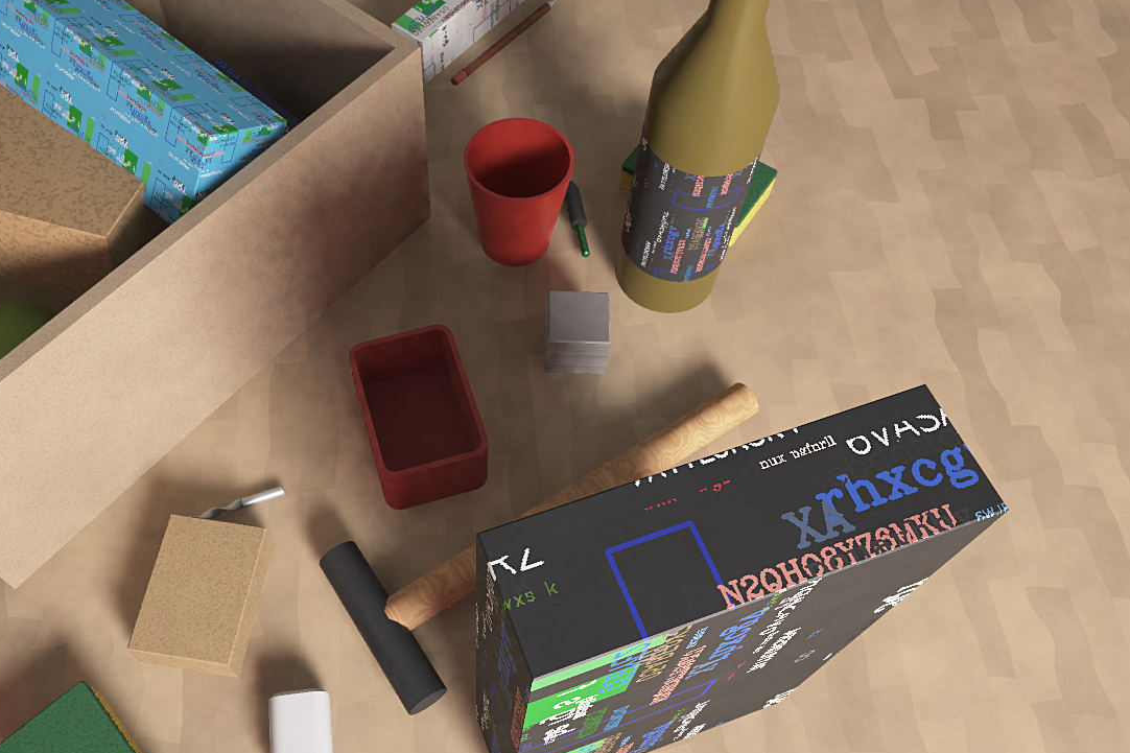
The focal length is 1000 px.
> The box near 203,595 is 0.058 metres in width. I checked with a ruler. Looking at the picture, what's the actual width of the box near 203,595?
0.058 metres.
